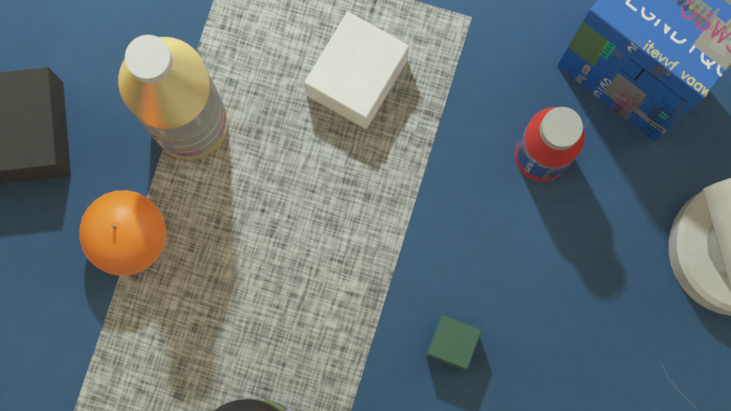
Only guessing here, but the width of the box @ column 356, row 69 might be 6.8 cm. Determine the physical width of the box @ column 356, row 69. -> 6.1 cm
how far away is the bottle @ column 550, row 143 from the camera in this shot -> 91.5 cm
